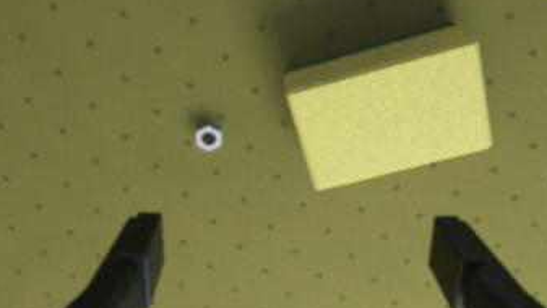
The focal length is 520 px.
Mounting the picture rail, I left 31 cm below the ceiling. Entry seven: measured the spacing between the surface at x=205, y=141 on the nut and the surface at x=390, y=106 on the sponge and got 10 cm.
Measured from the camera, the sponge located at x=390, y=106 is 24 cm away.
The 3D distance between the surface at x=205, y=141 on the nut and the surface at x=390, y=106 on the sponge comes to 10 cm.
